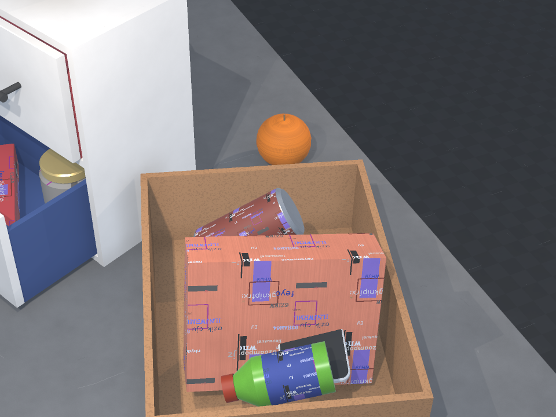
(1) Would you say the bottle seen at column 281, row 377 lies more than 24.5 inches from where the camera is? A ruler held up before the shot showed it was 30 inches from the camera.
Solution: yes
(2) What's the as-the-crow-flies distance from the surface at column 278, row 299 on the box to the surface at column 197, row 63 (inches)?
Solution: 21.5 inches
